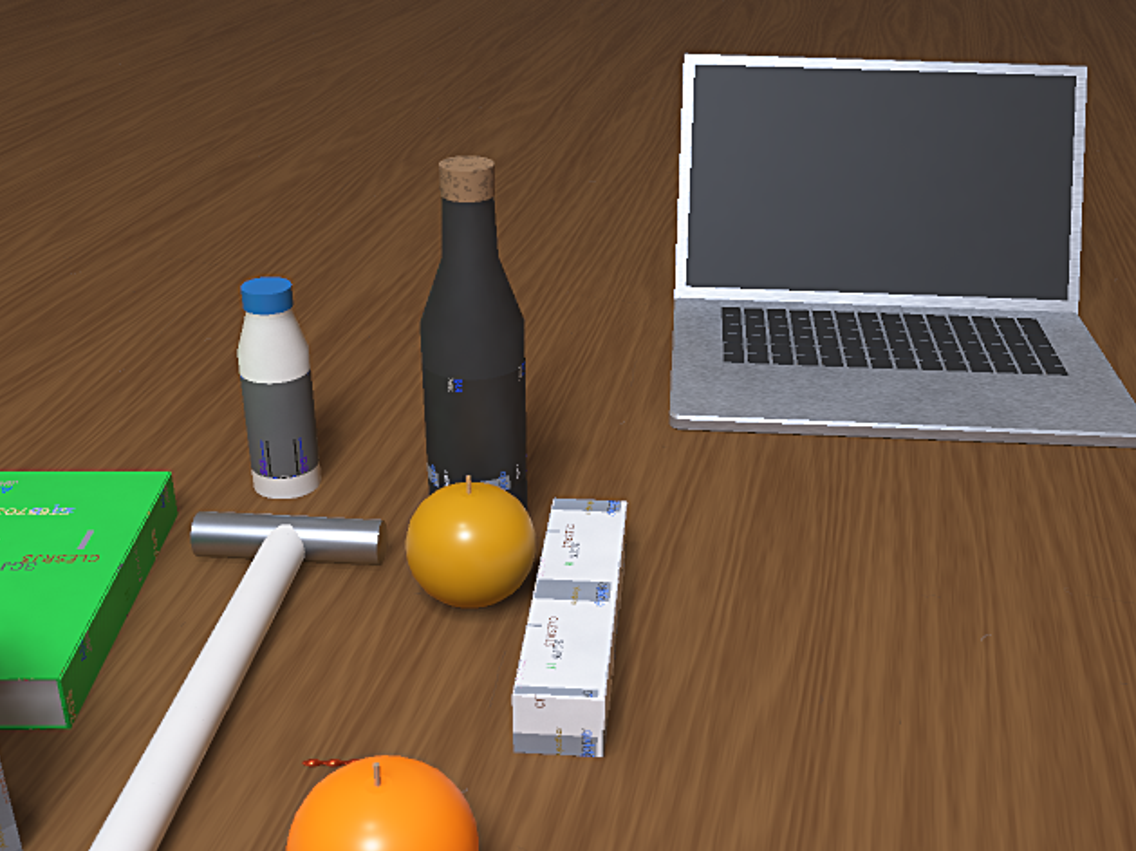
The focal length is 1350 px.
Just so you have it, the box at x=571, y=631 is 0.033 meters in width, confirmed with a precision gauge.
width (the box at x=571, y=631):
0.033 meters
